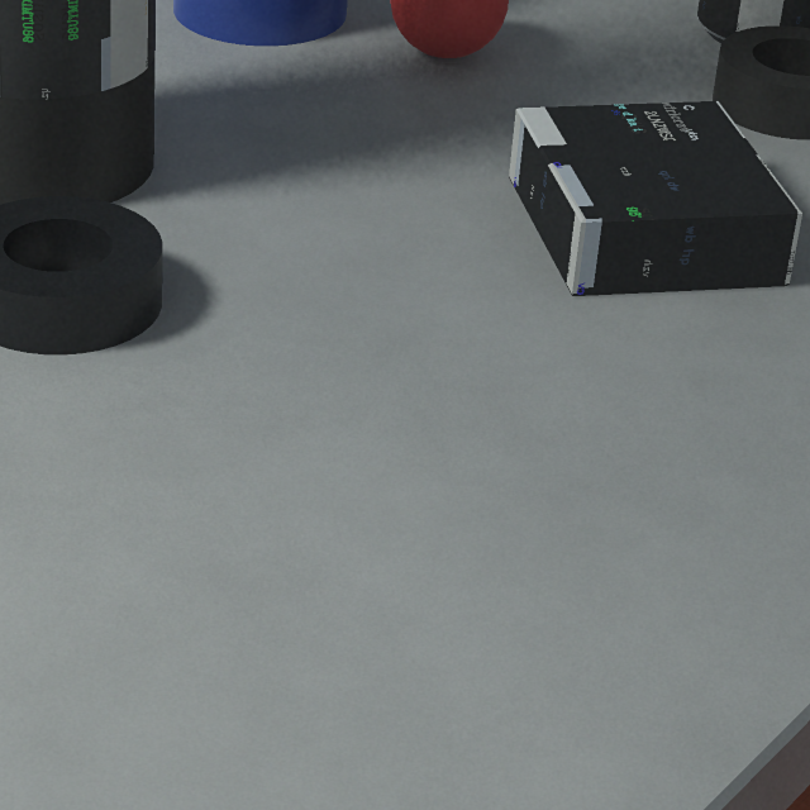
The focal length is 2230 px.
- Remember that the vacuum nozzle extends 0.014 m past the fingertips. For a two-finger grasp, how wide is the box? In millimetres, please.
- 83 mm
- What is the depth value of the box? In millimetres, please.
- 671 mm
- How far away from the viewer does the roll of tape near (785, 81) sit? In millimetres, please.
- 763 mm
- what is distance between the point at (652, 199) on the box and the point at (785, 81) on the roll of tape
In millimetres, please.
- 122 mm
